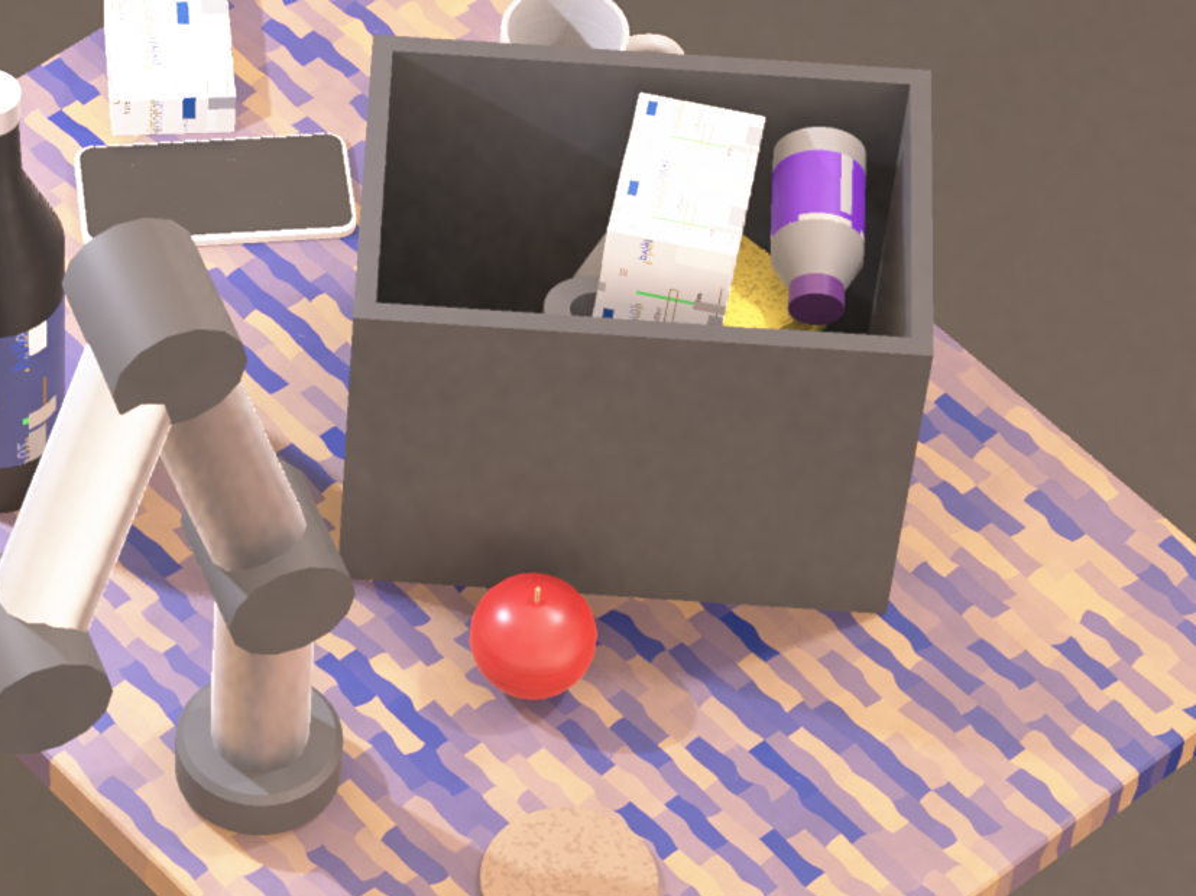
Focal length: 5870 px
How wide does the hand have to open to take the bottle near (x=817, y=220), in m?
0.05m.
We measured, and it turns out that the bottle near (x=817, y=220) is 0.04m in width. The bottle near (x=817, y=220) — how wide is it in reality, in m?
0.04m.
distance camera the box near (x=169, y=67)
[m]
2.76m.
